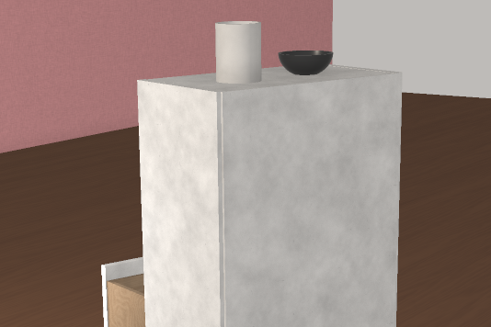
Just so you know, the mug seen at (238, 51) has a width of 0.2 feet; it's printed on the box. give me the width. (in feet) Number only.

0.2

